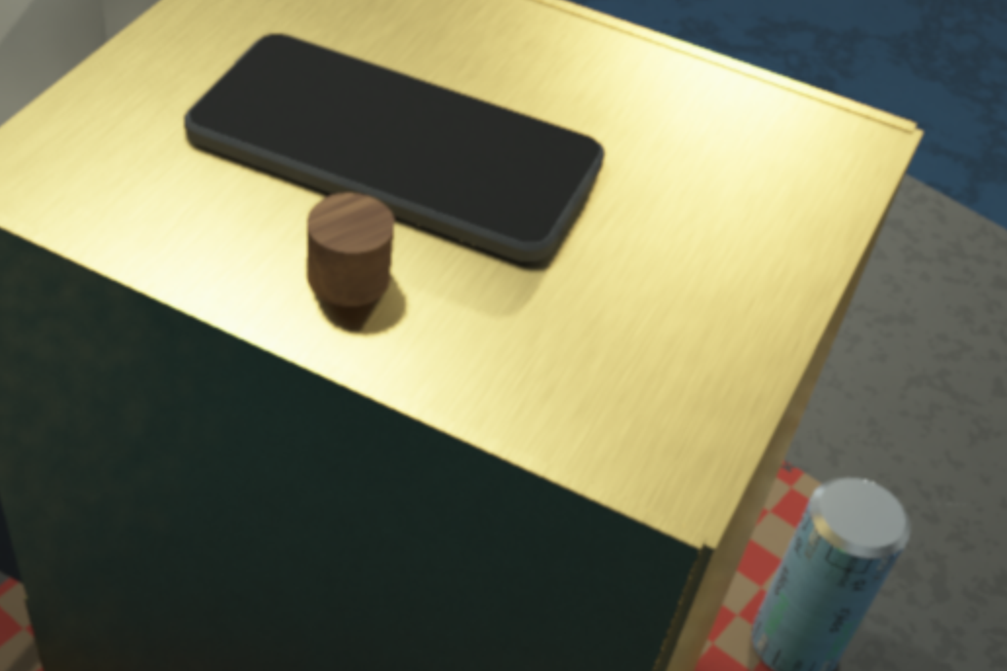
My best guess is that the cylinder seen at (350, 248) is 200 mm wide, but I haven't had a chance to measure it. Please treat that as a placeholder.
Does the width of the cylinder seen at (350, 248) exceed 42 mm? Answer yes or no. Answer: No
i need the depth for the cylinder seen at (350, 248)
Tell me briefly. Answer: Depth: 427 mm.
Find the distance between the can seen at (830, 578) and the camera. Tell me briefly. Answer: About 740 mm.
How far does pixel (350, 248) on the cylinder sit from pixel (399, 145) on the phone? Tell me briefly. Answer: About 74 mm.
